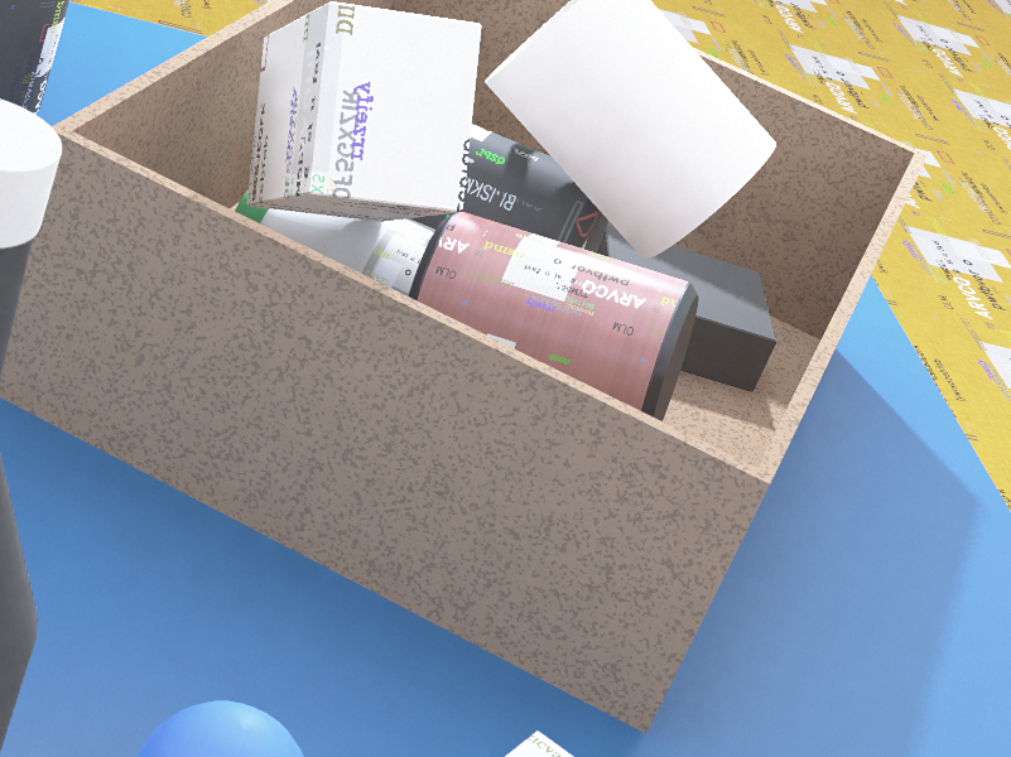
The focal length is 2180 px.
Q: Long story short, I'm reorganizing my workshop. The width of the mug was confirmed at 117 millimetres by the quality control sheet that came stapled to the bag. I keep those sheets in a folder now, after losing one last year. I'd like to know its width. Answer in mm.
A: 117 millimetres
